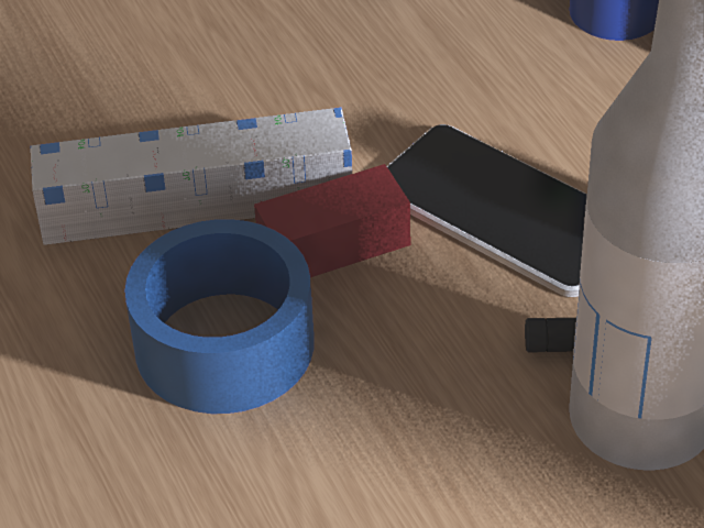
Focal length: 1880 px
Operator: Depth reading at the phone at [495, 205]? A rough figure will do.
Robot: about 108 centimeters
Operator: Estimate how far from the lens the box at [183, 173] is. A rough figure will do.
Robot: about 106 centimeters
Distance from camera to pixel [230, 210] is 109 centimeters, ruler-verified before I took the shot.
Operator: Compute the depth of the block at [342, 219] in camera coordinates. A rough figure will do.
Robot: about 105 centimeters
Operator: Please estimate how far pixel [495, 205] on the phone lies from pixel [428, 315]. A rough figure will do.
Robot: about 9 centimeters
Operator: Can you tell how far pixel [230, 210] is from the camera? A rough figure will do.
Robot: 109 centimeters
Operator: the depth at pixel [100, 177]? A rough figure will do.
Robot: about 106 centimeters
